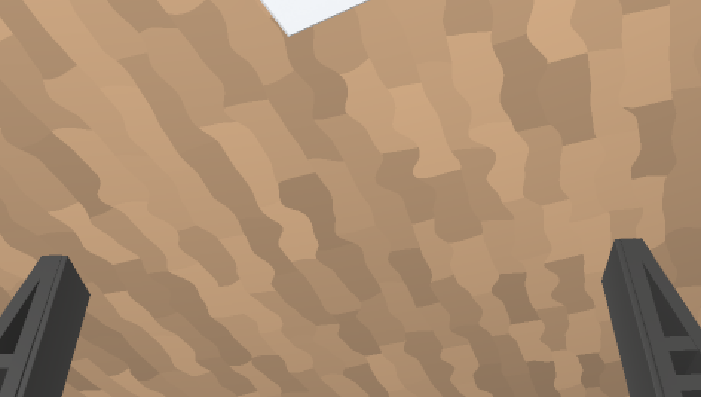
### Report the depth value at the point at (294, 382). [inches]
about 20.3 inches

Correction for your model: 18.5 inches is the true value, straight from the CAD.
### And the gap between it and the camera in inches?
18.5 inches

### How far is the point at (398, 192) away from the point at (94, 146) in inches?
about 5 inches

